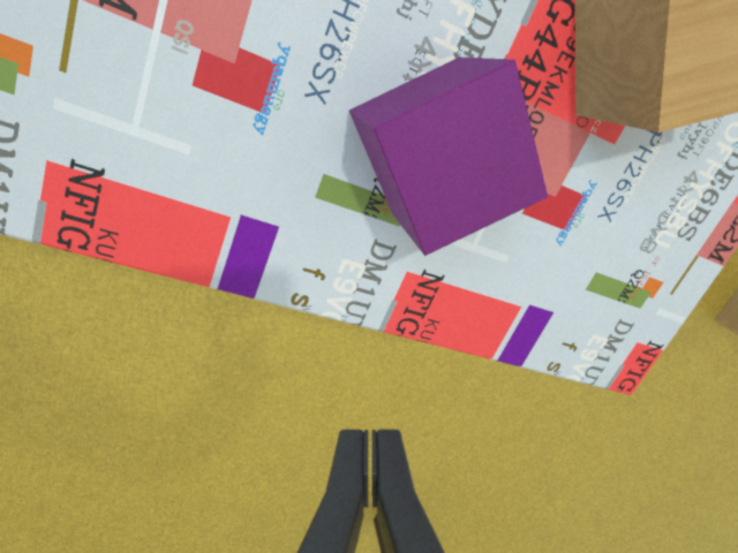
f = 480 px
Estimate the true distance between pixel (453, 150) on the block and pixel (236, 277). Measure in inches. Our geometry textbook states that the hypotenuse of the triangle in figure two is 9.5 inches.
5
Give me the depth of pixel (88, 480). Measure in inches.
48
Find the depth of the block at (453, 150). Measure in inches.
7
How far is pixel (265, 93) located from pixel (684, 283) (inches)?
10
